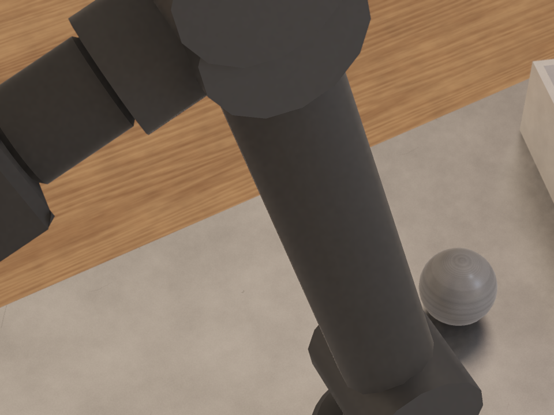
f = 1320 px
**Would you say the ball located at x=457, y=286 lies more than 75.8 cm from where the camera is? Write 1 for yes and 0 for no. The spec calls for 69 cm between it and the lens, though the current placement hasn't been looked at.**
1

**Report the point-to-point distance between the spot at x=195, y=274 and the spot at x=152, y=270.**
Approx. 3.4 cm

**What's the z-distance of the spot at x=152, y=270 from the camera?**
Approx. 101.5 cm

